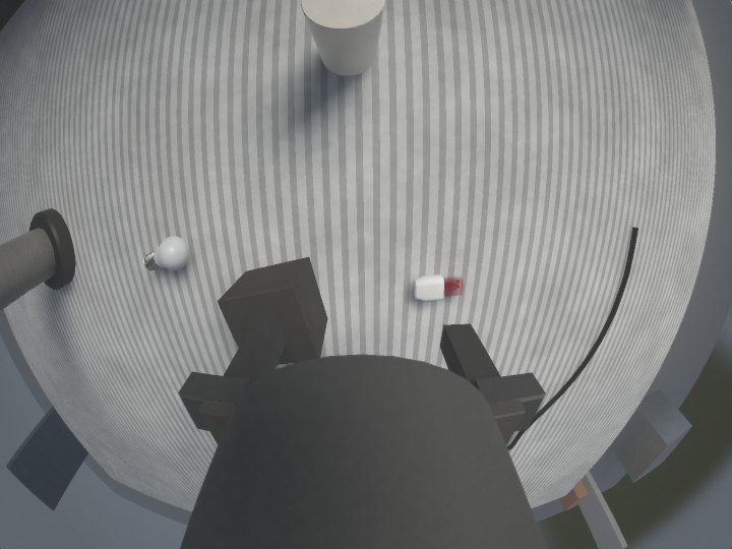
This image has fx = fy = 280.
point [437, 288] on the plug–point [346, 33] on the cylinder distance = 6 inches
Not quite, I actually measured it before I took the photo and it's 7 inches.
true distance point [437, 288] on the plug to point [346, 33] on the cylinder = 7 inches
